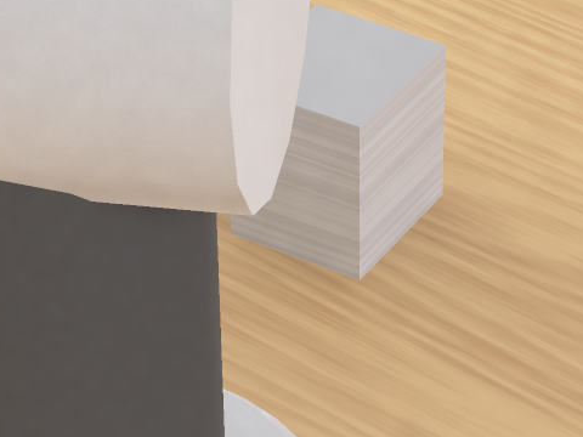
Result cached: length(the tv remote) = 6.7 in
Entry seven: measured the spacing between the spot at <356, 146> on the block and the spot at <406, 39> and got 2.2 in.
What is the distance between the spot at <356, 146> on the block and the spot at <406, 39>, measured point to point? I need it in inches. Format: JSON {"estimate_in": 2.2}
